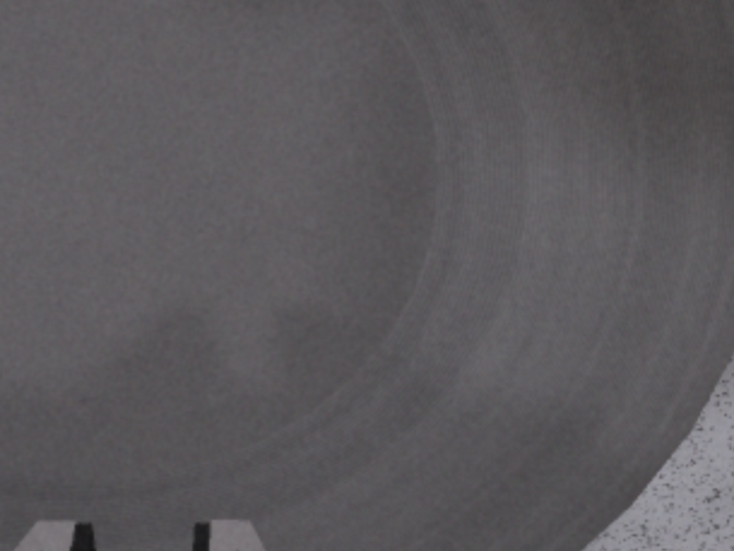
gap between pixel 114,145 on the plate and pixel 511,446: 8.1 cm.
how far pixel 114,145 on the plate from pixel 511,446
It's 8.1 cm, as stated.

